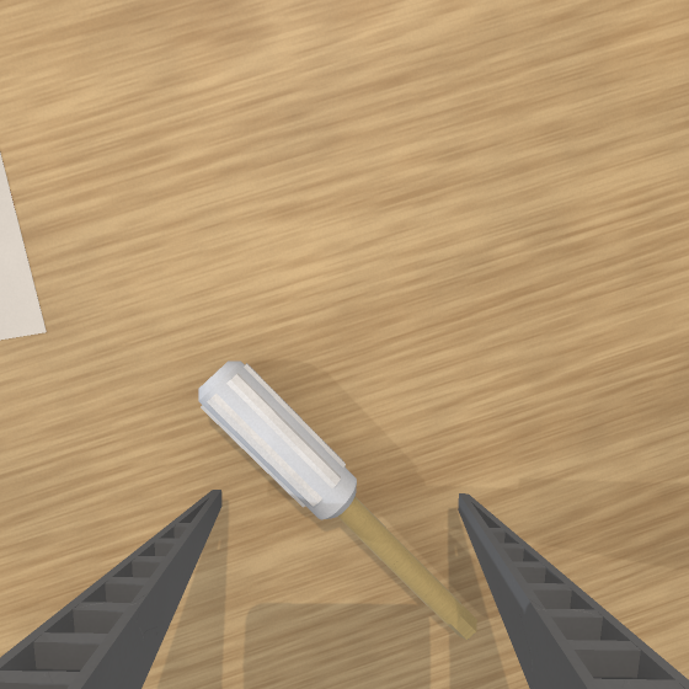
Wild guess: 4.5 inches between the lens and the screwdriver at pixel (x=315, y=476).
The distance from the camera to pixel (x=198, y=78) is 6.1 inches.
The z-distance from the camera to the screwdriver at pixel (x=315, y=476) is 6.1 inches.
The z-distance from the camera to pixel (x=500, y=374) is 7 inches.
